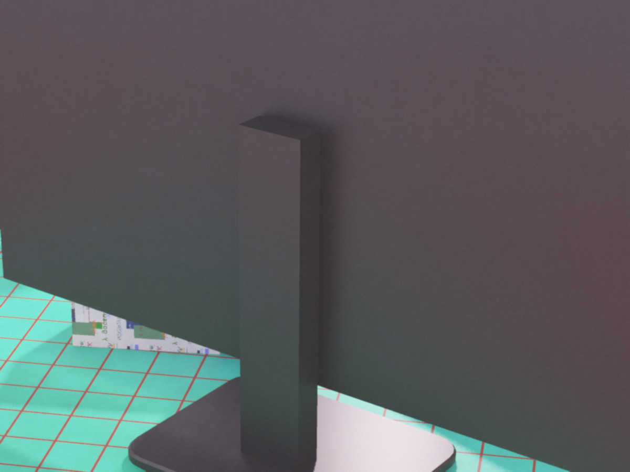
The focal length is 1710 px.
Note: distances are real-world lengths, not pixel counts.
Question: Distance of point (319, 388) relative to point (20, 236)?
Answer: 28.4 cm.

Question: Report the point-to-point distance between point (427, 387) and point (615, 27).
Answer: 31.7 cm.

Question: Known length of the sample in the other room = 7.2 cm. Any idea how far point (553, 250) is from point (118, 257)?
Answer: 40.1 cm.

